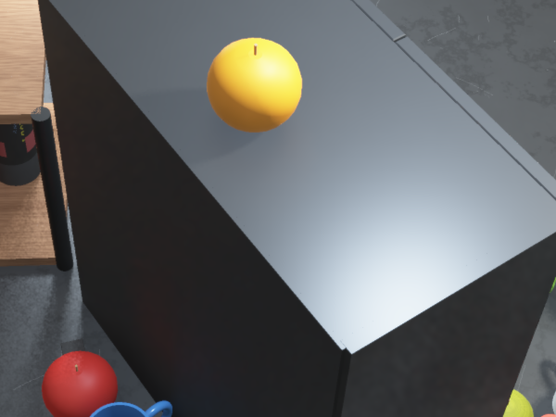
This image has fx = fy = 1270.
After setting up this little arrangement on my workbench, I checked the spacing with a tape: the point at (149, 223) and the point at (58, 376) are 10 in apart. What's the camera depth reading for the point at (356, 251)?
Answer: Depth: 32 in.
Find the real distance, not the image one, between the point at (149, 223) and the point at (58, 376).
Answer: It comes to 10 in.
